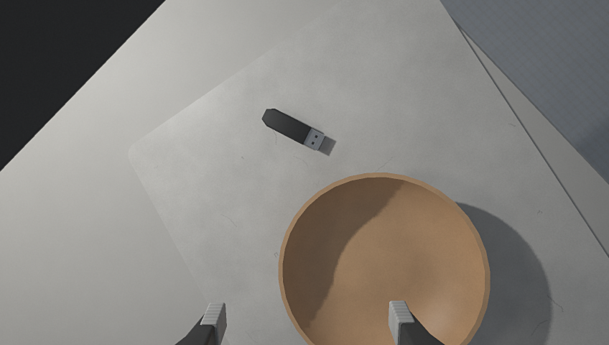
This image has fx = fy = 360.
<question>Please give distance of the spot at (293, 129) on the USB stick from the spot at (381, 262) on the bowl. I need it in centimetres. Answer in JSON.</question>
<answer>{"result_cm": 11.3}</answer>
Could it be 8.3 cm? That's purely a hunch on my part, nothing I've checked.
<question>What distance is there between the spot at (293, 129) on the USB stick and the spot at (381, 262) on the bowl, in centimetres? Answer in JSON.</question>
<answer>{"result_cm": 11.3}</answer>
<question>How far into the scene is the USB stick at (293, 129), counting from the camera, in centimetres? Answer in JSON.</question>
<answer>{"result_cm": 25.9}</answer>
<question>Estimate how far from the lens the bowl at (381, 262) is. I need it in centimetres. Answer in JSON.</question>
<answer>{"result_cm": 25.3}</answer>
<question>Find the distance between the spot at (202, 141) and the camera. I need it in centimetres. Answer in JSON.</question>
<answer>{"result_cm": 28.1}</answer>
